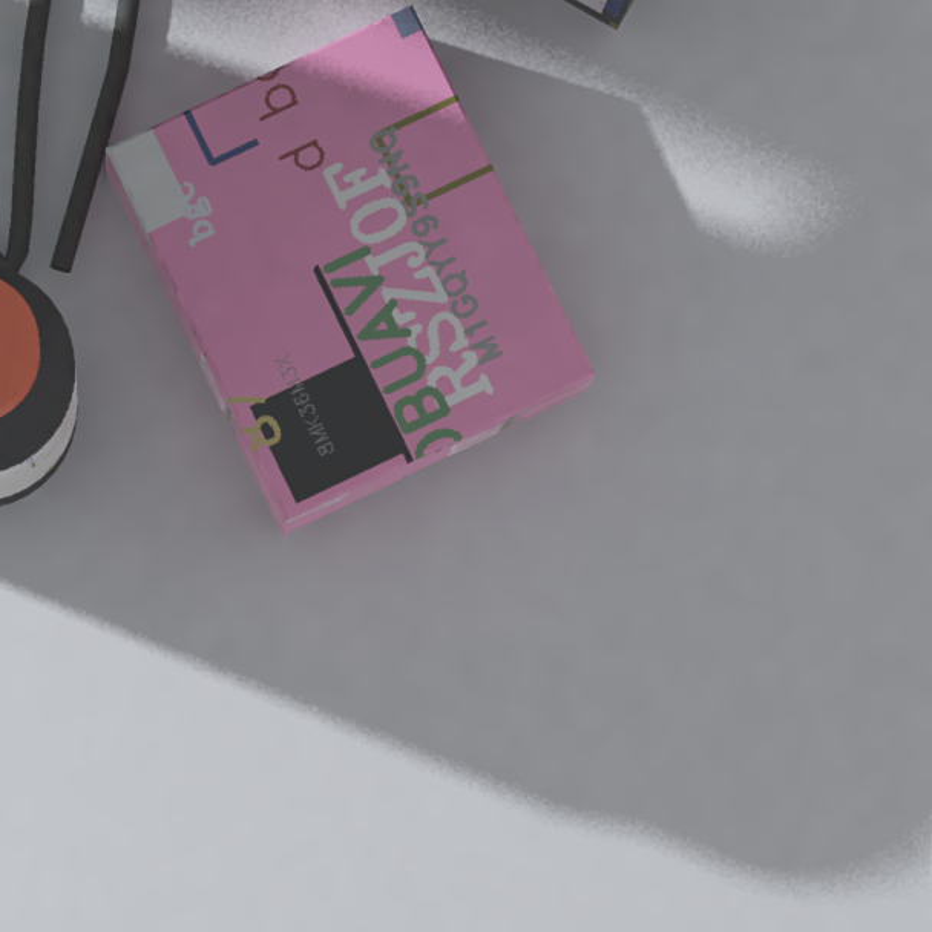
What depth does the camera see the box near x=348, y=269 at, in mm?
1138 millimeters
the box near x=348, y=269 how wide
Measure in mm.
77 millimeters
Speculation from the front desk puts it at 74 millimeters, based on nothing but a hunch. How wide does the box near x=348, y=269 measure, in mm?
77 millimeters
